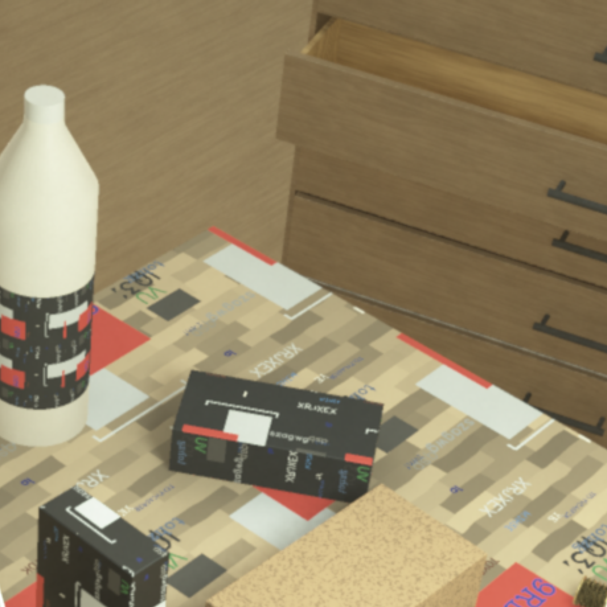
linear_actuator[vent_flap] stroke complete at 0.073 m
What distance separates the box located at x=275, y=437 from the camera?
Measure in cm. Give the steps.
Real span ≈ 16.6 cm
Edge pixels: (176, 419), (374, 454)
Span in the image = √((374 - 176)² + (454 - 419)²) = 201 px
Focal length ≈ 2060 px
Distance from the camera = focal length × real span / span in the image = 2060 × 16.6 / 201 = 170.1 cm
